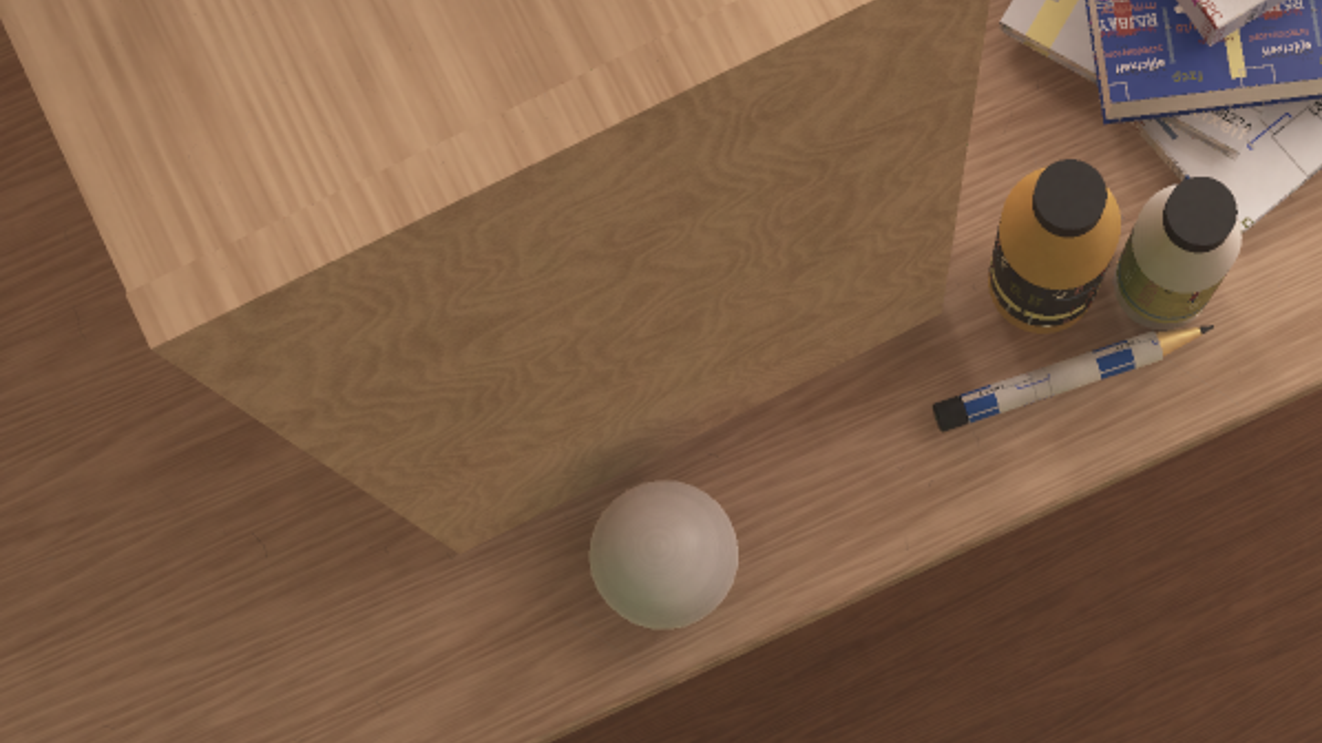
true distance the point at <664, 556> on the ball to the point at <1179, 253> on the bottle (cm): 25.8
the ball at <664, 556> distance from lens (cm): 95.7
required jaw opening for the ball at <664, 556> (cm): 6.4
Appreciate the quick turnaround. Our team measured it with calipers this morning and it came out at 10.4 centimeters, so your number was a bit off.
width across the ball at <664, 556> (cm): 10.4
